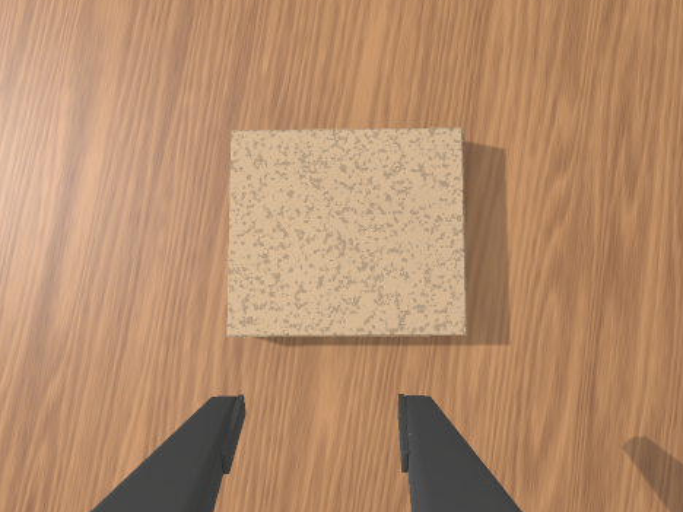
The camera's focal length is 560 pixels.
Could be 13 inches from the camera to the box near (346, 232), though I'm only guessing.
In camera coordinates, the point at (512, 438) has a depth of 10 inches.
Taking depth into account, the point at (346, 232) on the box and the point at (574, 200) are 4 inches apart.
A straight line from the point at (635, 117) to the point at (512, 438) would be 6 inches long.
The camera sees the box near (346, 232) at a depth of 9 inches.
